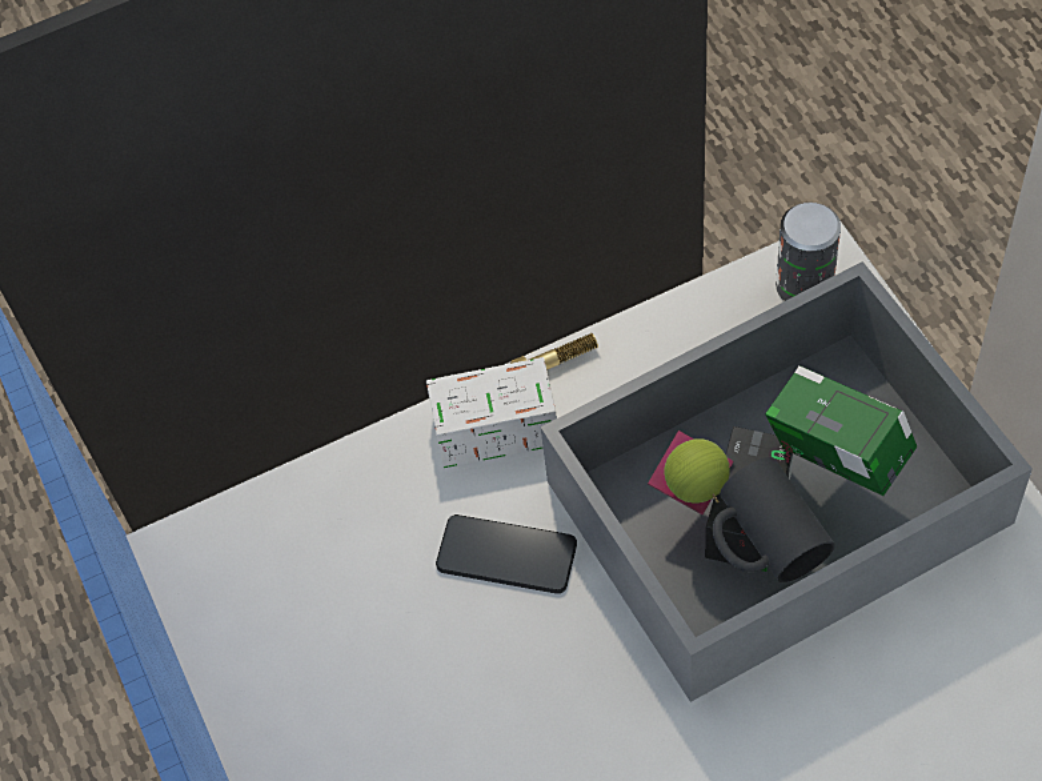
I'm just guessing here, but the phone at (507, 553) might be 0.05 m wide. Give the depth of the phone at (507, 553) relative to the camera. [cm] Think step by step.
True size ≈ 6.6 cm
Endpoints: (501, 582), (511, 524)
Size in the image = sqrt((511 - 501)^2 + (582 - 524)^2) = 59 px
Focal length ≈ 1880 px
Depth = focal length * true size / size in the image = 1880 * 6.6 / 59 = 210.3 cm
